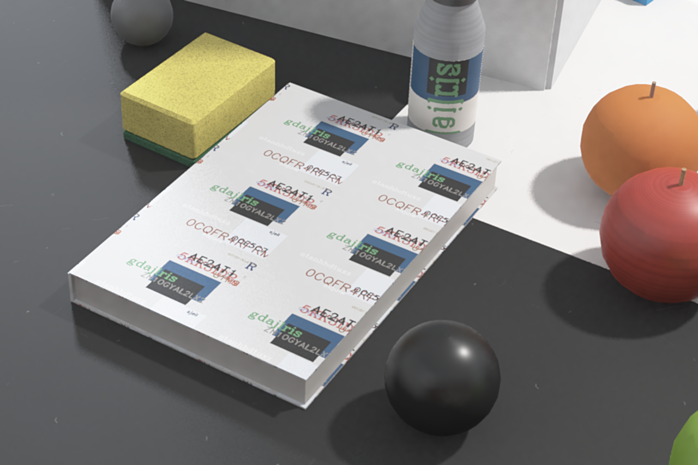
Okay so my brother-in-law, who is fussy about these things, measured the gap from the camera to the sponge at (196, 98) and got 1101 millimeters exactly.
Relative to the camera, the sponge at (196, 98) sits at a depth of 1101 millimeters.
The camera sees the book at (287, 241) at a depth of 1004 millimeters.
